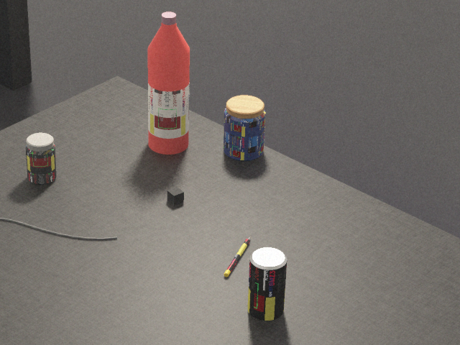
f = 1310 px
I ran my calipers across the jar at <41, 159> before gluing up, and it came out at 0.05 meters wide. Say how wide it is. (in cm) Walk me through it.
Real span = 5.0 cm (given)
So the width is 5.0 cm.
